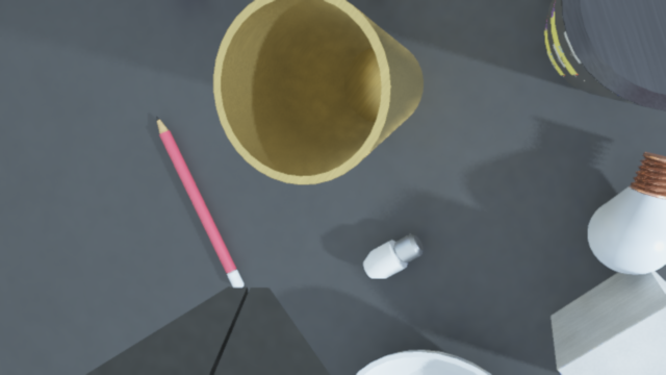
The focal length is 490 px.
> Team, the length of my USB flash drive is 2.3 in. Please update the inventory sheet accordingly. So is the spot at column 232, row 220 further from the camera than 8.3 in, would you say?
yep
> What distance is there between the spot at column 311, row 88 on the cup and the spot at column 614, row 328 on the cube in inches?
6.9 in
